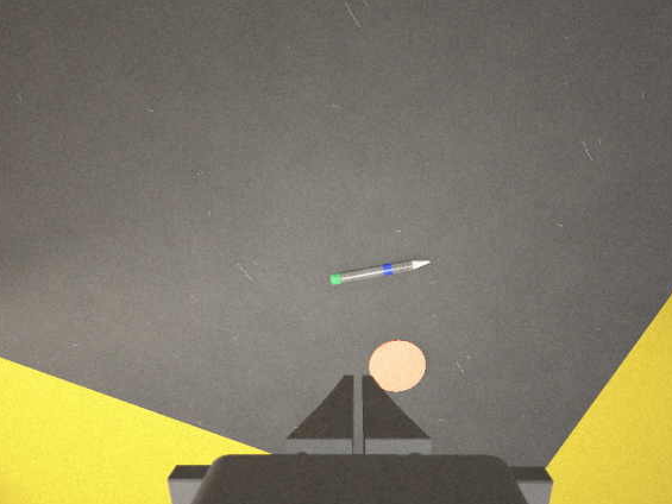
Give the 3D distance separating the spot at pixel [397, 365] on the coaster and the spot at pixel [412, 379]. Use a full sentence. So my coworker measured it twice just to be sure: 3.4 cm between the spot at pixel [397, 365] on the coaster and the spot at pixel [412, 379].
In the real scene, the spot at pixel [397, 365] on the coaster and the spot at pixel [412, 379] are separated by 3.4 cm, point to point.
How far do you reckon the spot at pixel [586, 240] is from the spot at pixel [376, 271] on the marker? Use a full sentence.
Taking depth into account, the spot at pixel [376, 271] on the marker and the spot at pixel [586, 240] are 30.6 cm apart.
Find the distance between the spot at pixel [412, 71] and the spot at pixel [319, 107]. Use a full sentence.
The vector from the spot at pixel [412, 71] to the spot at pixel [319, 107] has a length of 12.3 cm.
